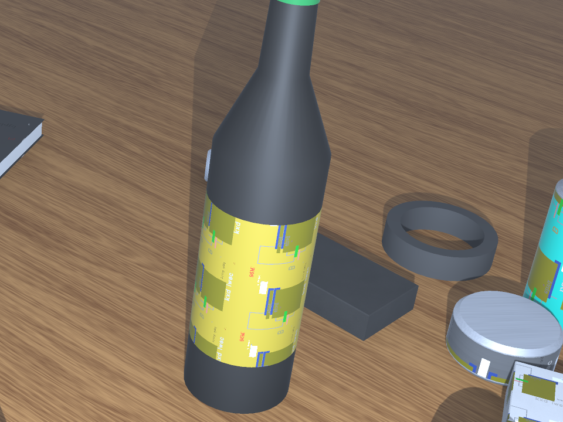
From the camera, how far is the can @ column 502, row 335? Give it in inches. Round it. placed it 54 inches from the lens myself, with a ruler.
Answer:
54 inches
